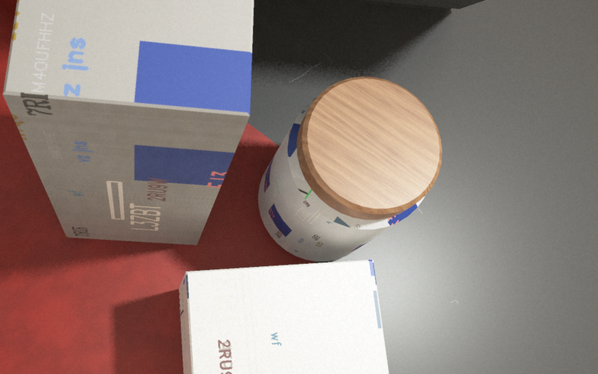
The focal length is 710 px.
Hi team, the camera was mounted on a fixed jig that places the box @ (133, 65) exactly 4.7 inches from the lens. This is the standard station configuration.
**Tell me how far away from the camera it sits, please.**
Using the given value, 4.7 inches.

